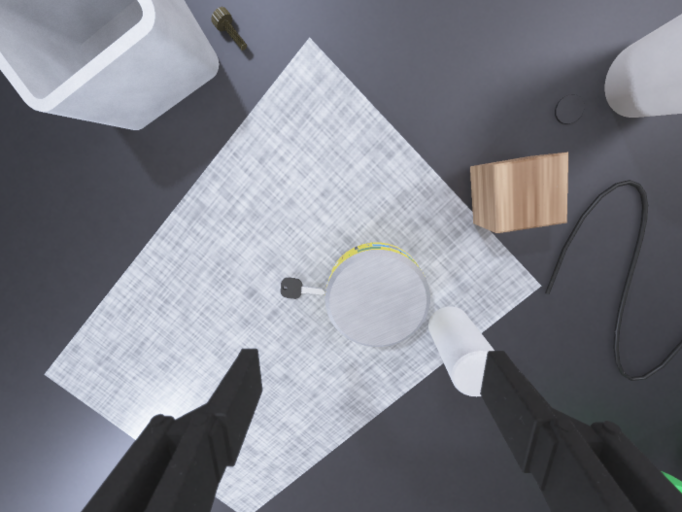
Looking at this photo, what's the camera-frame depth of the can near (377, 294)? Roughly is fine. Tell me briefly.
About 24 cm from the camera.

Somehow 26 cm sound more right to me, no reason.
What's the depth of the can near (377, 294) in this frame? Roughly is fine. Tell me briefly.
About 24 cm from the camera.

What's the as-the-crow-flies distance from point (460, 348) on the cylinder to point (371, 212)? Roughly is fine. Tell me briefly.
Roughly 13 cm in a straight line.

